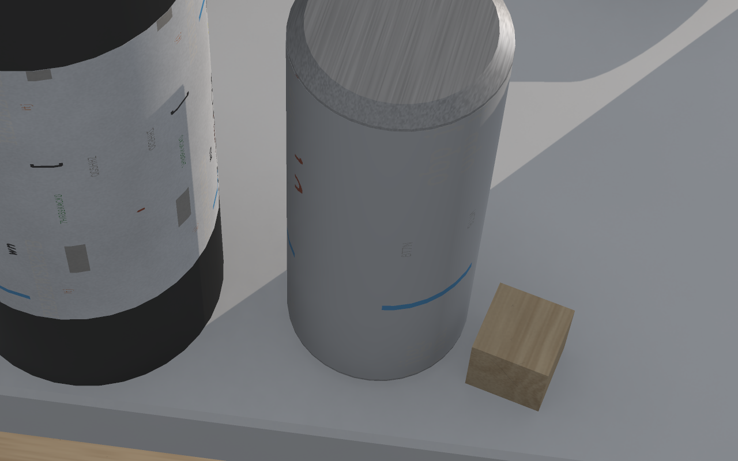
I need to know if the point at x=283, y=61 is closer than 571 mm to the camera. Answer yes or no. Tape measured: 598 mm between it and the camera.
No.

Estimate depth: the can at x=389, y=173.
431 mm.

